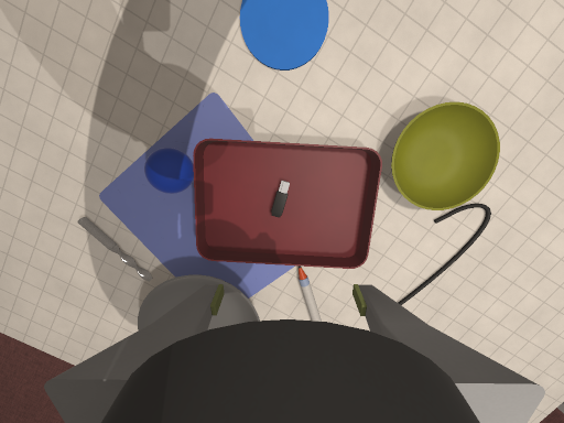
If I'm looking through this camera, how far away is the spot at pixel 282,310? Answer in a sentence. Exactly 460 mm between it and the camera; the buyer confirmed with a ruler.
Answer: It's 460 mm.
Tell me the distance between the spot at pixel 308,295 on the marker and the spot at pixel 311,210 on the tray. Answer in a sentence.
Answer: It comes to 157 mm.
